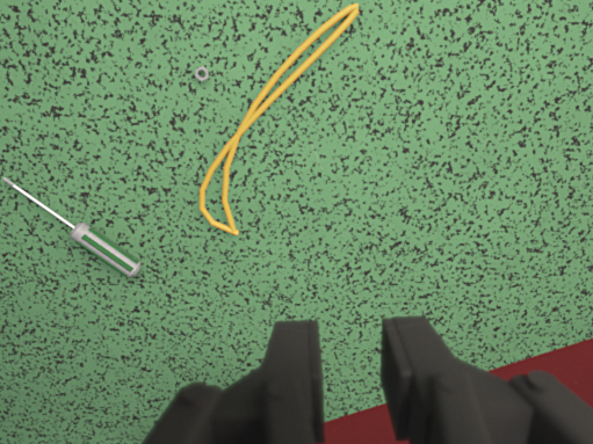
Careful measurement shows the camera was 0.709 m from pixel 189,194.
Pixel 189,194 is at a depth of 0.709 m.
